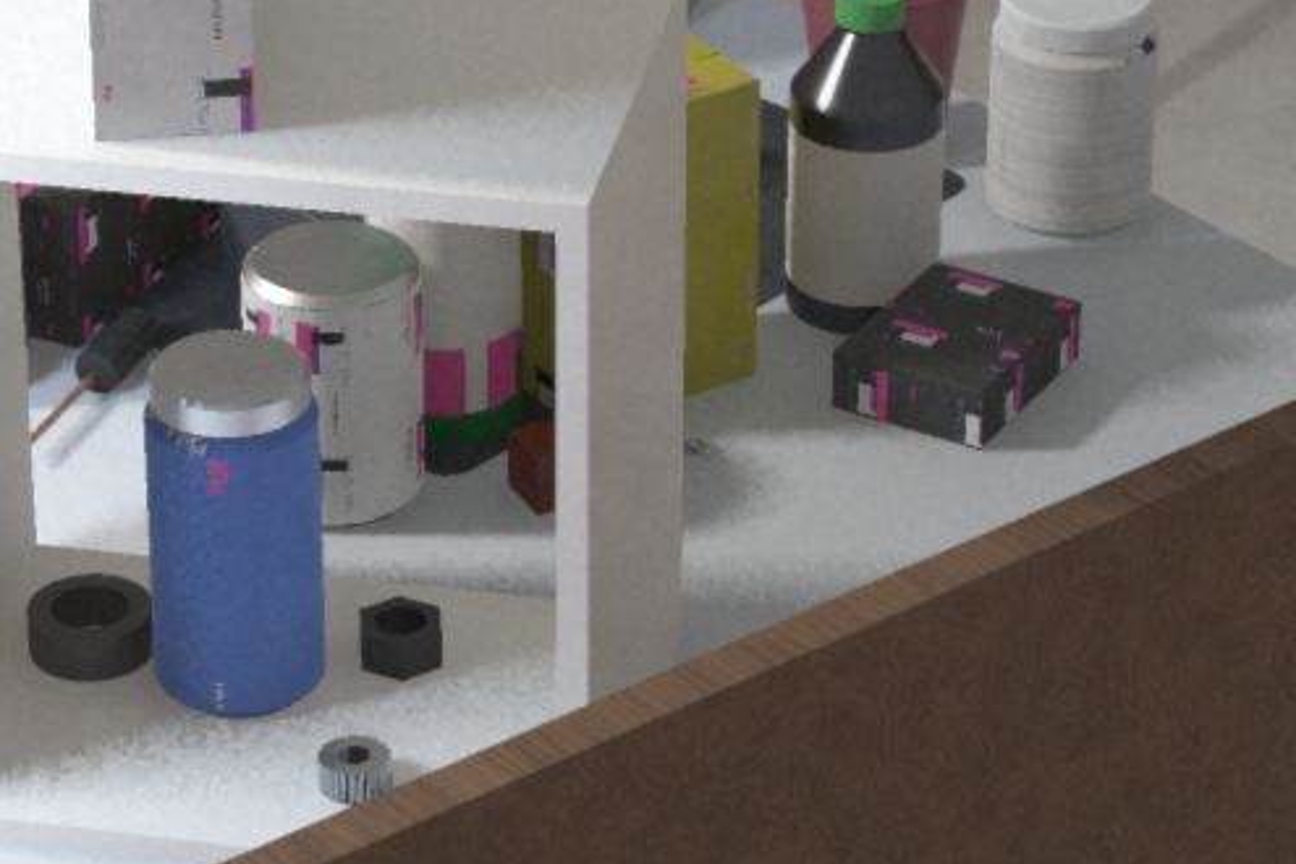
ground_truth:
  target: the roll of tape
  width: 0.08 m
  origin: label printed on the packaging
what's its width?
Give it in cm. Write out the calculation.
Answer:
True size ≈ 8.0 cm, as given
Answer: 8.0 cm
